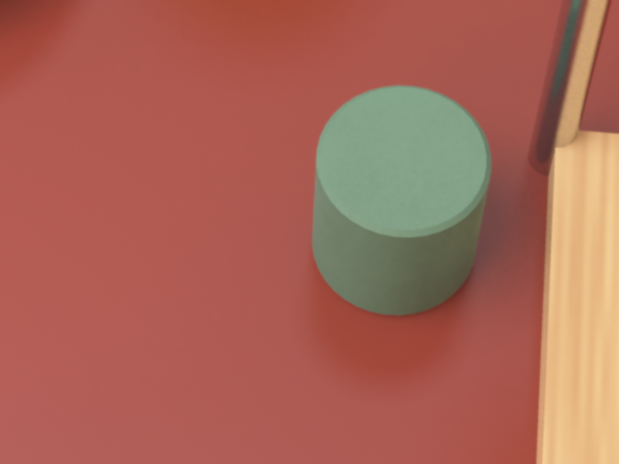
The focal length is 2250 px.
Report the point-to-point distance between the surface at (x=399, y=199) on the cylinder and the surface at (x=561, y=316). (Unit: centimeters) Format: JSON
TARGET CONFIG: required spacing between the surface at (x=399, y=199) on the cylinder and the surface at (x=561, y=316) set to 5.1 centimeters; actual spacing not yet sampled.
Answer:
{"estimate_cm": 4.9}
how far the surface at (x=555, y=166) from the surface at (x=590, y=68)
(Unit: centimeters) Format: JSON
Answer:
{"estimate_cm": 3.4}
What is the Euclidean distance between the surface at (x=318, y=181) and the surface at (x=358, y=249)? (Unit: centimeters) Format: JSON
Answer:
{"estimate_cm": 1.8}
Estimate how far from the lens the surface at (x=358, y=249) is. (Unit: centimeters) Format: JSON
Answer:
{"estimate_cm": 49.5}
